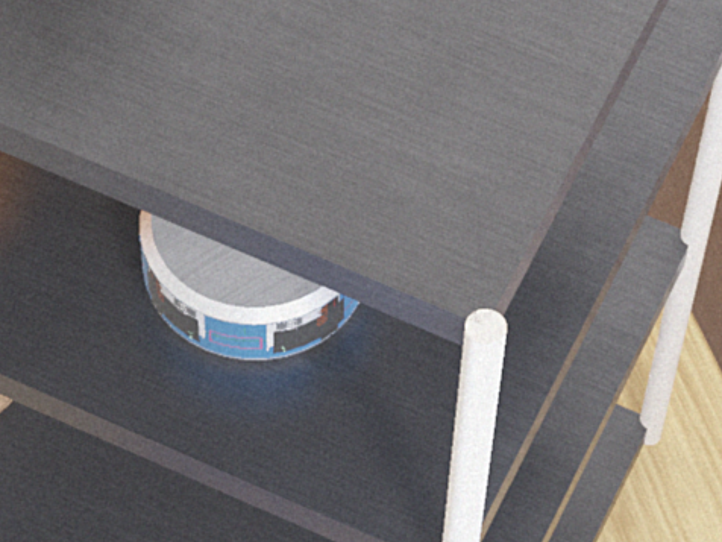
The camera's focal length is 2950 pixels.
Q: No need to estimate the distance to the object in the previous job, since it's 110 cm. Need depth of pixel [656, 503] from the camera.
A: 148.4 cm.
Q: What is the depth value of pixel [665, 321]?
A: 139.9 cm.
